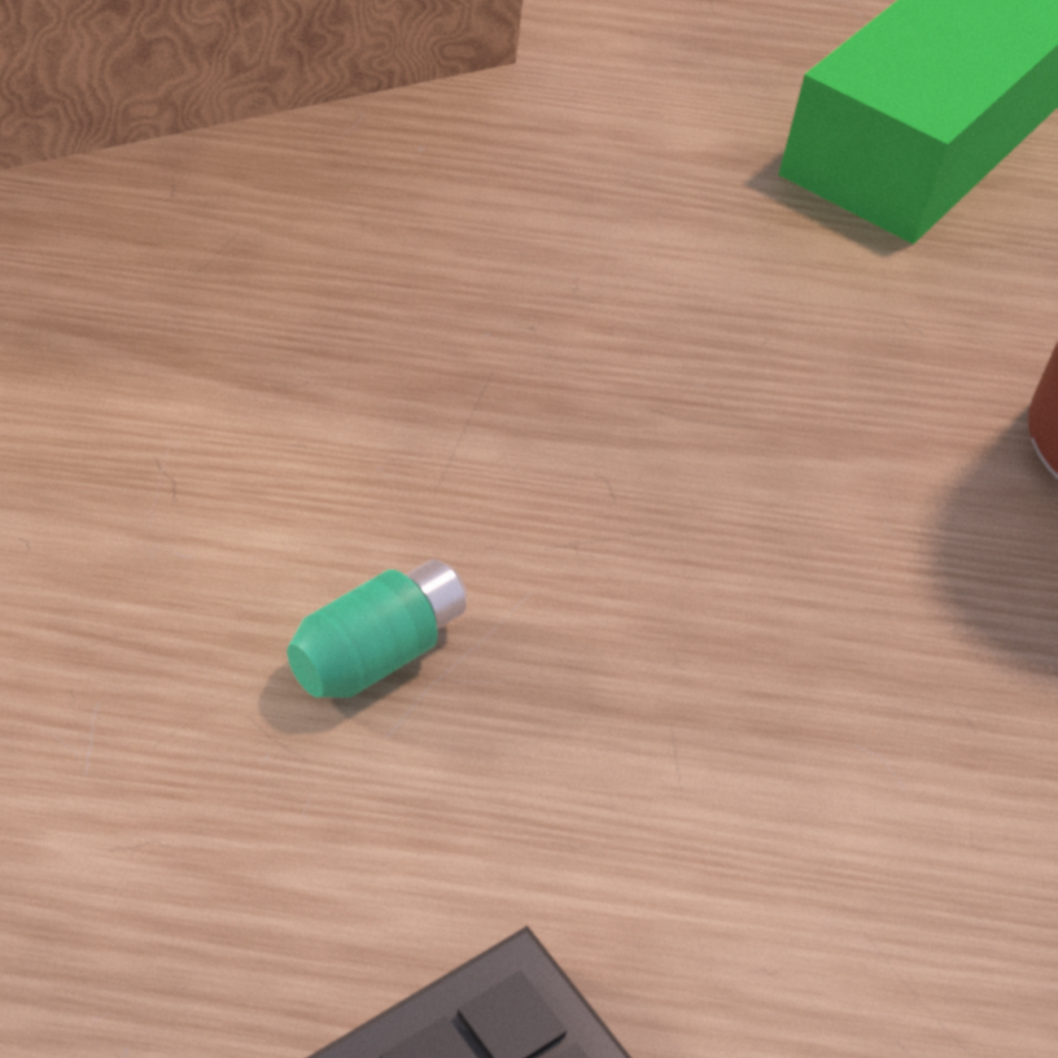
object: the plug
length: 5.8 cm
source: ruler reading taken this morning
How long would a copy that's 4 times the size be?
23.2 cm.
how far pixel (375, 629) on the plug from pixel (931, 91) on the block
32.3 cm.
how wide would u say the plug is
2.6 cm.
